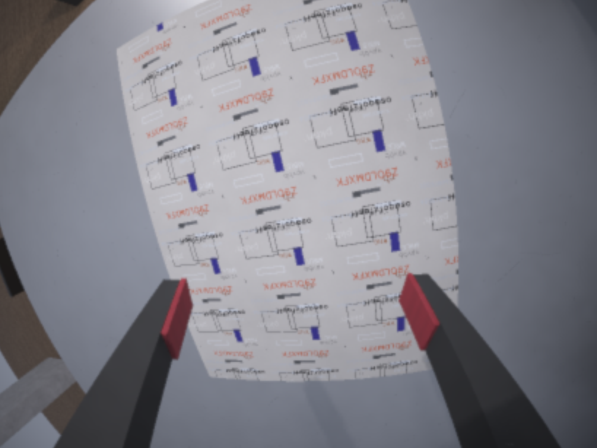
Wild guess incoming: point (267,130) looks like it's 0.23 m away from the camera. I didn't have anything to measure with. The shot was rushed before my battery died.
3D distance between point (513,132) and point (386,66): 0.09 m
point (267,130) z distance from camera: 0.168 m
